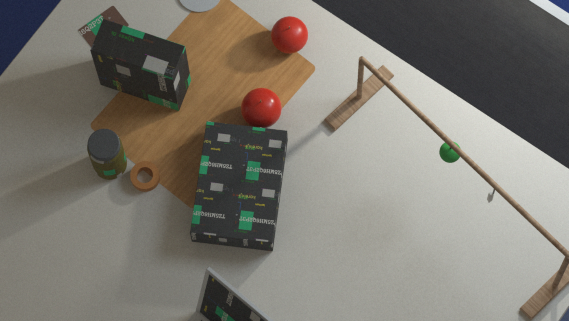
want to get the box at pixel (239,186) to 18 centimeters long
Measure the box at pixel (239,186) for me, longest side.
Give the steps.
Distance from the camera: about 369.3 cm
Edge pixels: (230, 246), (247, 126)
Span in the image = sqrt((247 - 230)^2 + (246 - 126)^2) = 121 px
Focal length: about 1960 px
Actual span = distance from the camera * span in the image / focal length = 369.3 * 121 / 1960 = 22.8 cm
